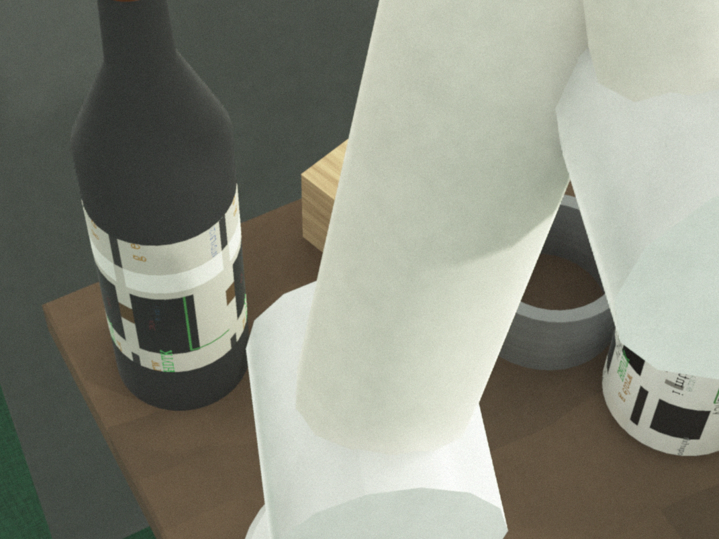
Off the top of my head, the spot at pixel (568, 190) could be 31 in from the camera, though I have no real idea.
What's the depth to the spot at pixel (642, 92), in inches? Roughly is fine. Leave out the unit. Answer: 15
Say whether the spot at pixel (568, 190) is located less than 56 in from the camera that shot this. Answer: yes
